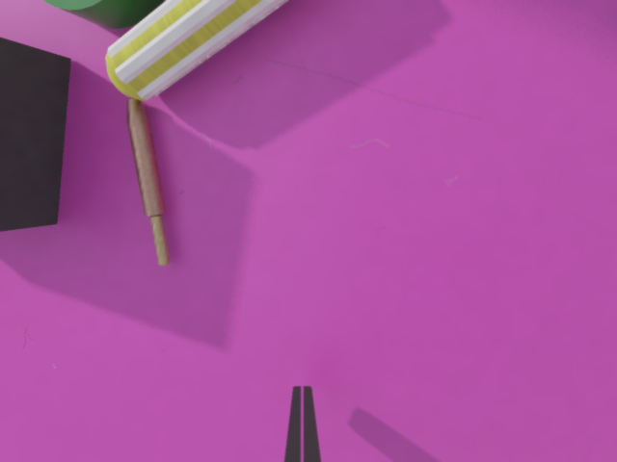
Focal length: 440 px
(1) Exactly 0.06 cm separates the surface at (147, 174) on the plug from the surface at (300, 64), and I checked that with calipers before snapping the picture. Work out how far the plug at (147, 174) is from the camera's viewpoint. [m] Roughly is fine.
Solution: The depth is 0.15 metres.
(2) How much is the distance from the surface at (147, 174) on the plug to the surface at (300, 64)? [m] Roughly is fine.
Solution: Roughly 0.06 metres. The 0.06 cm figure must have the wrong number or unit.
